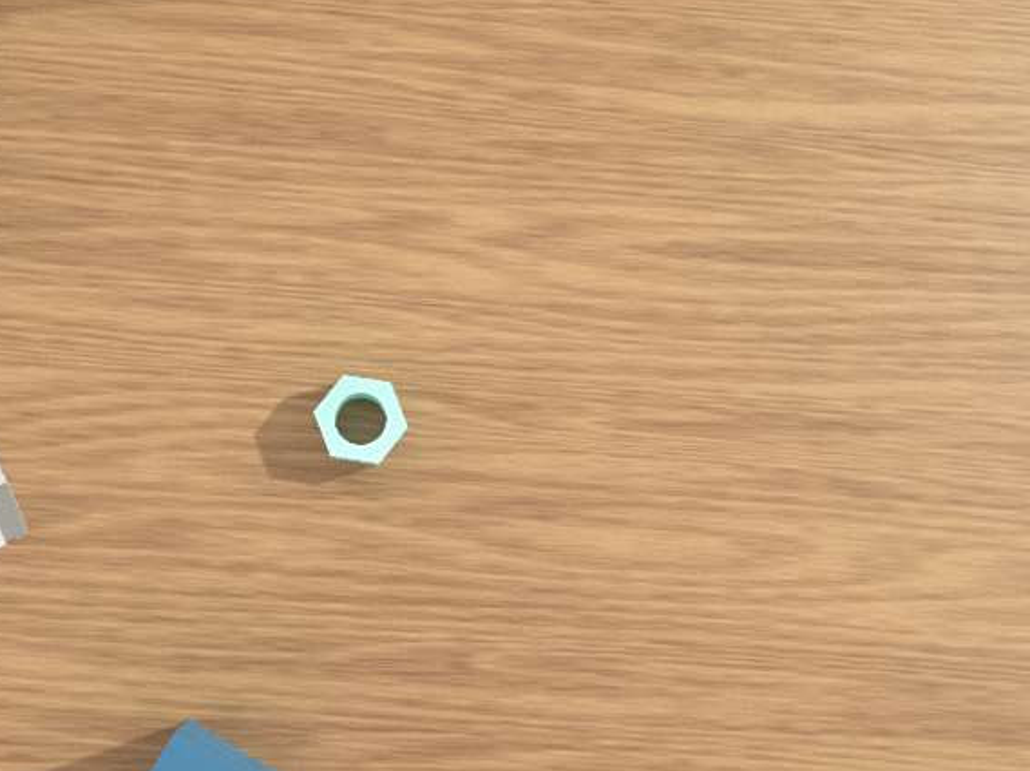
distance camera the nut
Close to 46.9 cm.
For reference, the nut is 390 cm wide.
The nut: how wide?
Roughly 2.6 cm. The 390 cm figure must have the wrong number or unit.
